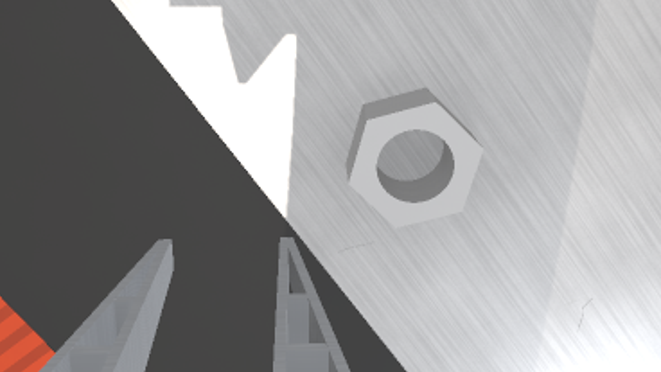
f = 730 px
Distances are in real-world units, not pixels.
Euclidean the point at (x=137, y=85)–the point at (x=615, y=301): 7.5 inches
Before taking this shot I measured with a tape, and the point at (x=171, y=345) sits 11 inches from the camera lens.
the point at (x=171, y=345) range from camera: 11 inches
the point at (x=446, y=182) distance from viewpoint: 9.4 inches
